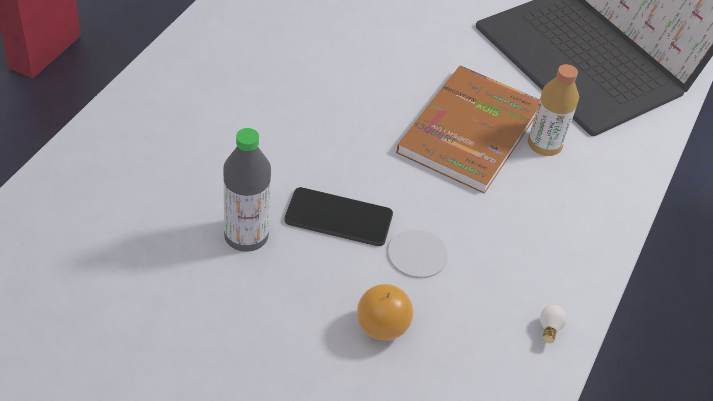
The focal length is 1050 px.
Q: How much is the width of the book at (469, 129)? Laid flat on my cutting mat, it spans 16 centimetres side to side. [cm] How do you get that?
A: True span = 16.0 cm (your figure)
Answer: 16.0 cm
